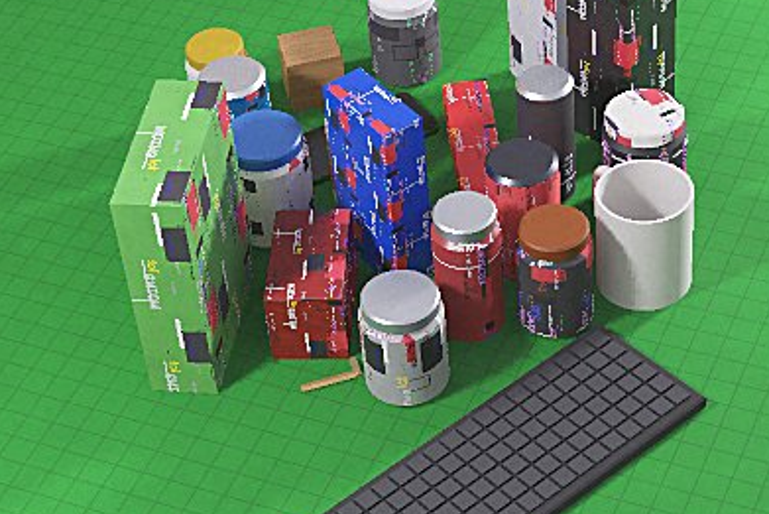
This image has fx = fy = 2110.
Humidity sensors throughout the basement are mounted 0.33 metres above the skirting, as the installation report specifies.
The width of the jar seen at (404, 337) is 0.07 metres.
